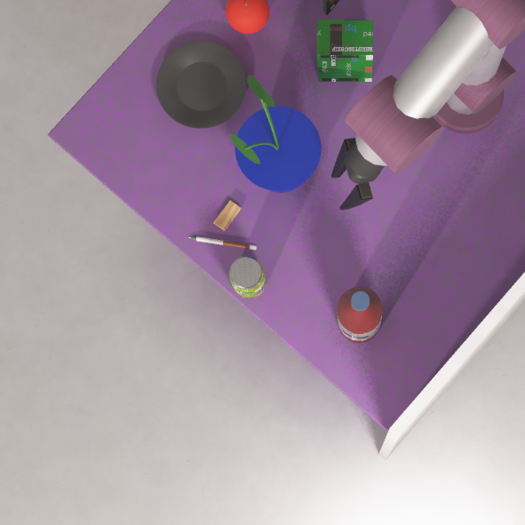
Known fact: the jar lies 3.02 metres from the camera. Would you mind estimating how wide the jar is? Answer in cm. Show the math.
Depth: about 302.0 cm (given)
Edge pixels: (232, 284), (263, 269)
Size in the image = sqrt((263 - 232)^2 + (284 - 269)^2) = 34 px
Focal length: about 1760 px
Actual size = depth * size in the image / focal length = 302.0 * 34 / 1760 = 5.8 cm
